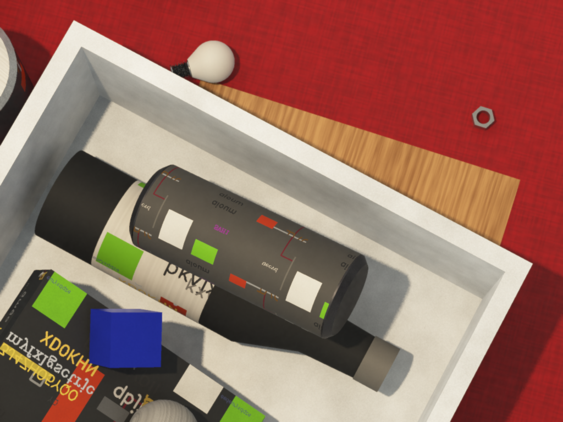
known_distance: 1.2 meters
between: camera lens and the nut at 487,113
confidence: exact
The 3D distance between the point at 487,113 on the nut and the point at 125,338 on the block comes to 0.3 meters.
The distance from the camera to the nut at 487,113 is 1.2 meters.
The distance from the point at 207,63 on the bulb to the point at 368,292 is 0.18 meters.
